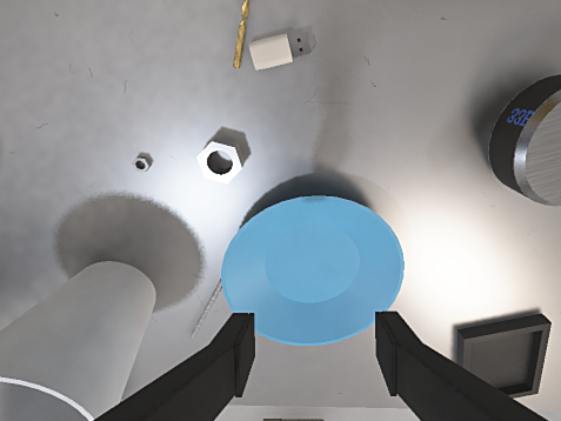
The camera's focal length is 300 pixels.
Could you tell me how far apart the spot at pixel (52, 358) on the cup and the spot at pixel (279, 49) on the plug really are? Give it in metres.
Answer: Around 0.203 metres.
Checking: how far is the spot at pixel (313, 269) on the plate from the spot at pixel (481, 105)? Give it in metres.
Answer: Around 0.175 metres.
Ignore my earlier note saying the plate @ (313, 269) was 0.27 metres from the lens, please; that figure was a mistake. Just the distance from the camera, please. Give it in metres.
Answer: Around 0.248 metres.
